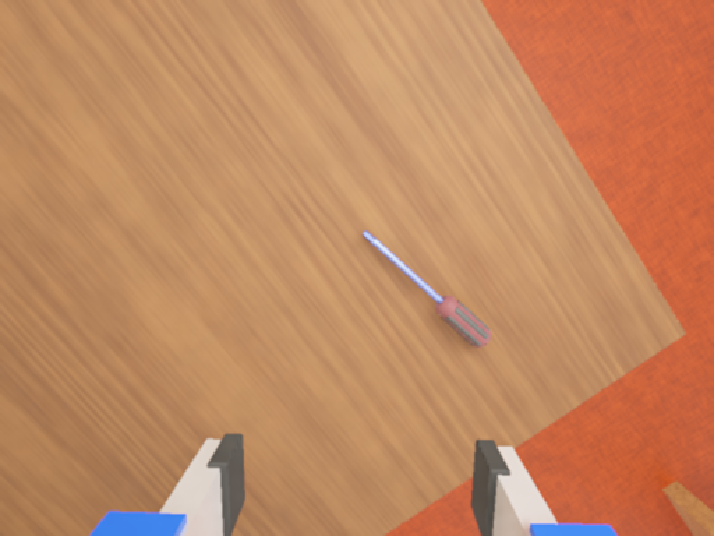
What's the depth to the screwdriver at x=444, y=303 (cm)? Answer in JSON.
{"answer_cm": 31.4}
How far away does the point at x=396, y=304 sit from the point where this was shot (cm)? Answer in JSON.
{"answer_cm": 32.9}
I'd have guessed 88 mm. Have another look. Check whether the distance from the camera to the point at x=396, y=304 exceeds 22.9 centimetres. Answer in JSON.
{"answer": true}
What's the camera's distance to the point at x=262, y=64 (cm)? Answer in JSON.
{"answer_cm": 29.7}
